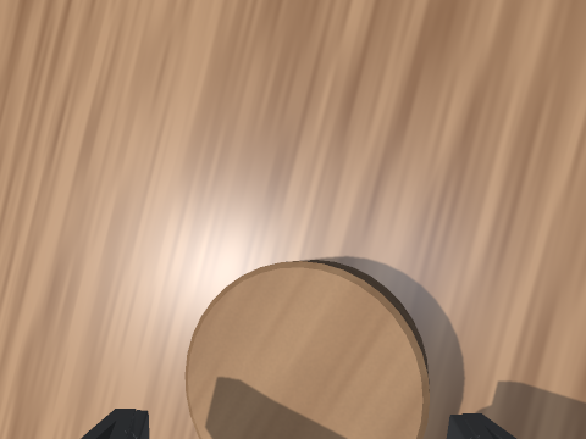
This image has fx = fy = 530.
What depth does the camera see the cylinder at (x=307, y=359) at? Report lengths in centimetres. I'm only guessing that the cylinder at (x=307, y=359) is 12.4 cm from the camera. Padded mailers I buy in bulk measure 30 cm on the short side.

around 11.8 cm

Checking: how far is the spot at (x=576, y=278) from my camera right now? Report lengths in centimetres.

around 12.6 cm

